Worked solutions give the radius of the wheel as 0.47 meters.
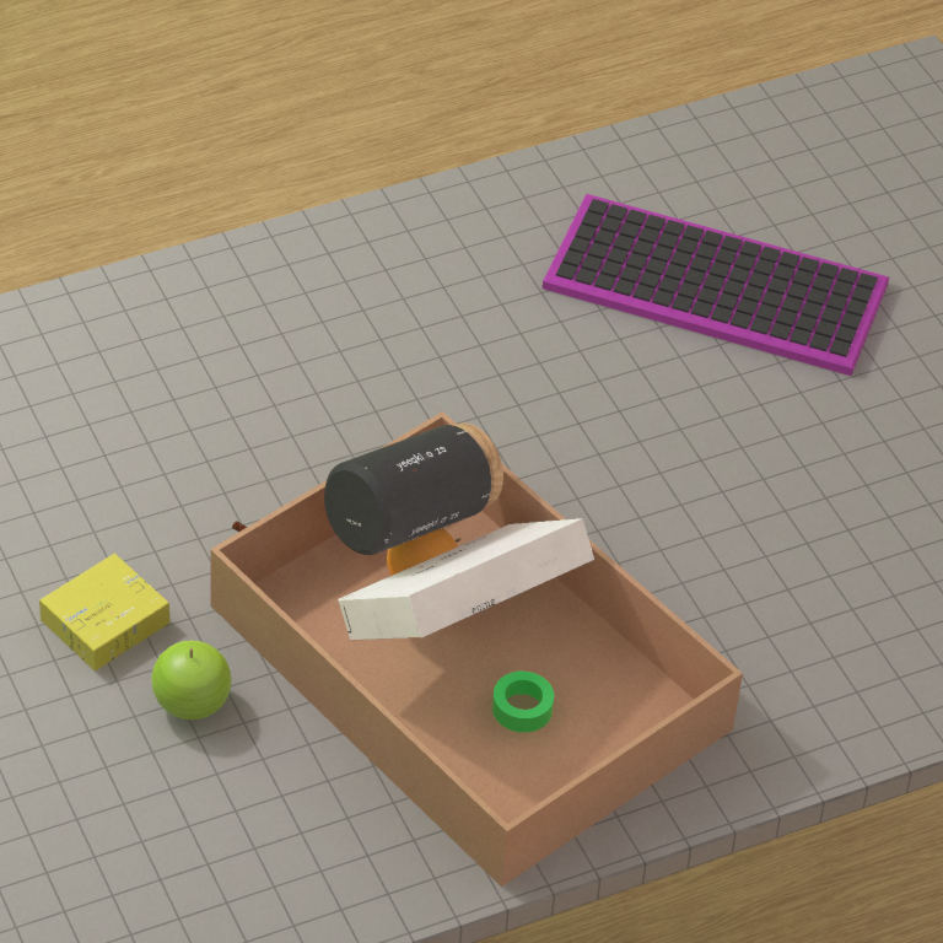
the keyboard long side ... 0.3 meters.
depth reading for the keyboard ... 3.32 meters.
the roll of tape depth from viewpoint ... 2.96 meters.
